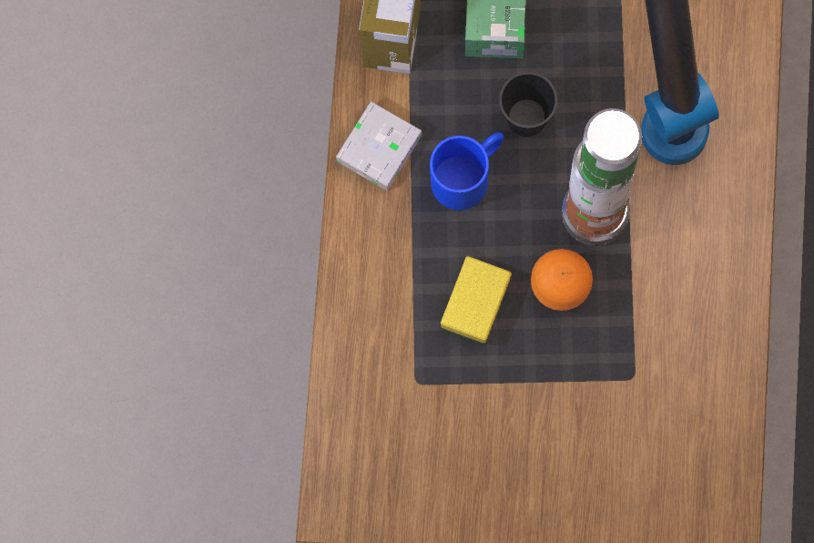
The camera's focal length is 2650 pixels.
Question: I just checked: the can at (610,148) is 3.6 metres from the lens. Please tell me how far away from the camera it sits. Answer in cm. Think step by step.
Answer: Depth ≈ 360.0 cm, as given
Answer: 360.0 cm
